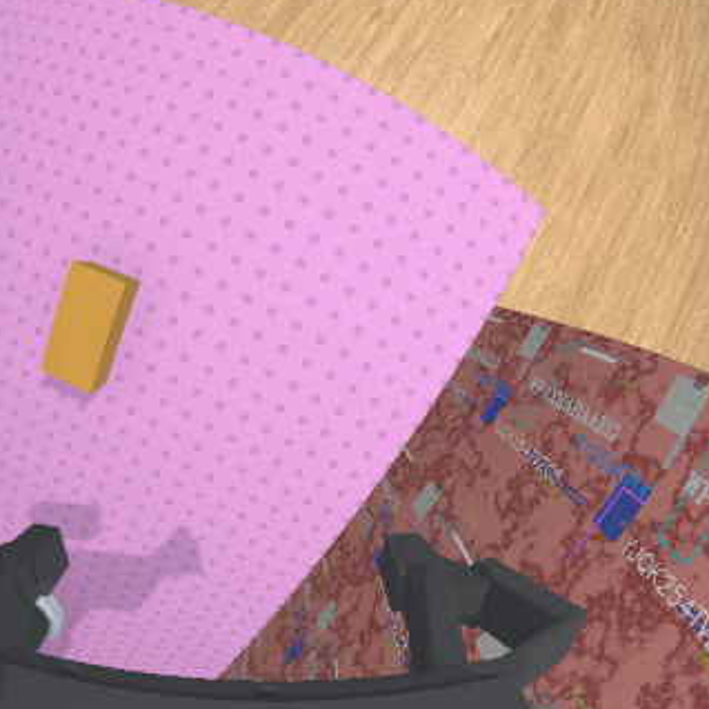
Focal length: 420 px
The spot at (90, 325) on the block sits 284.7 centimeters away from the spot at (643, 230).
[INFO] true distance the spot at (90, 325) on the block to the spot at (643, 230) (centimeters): 284.7
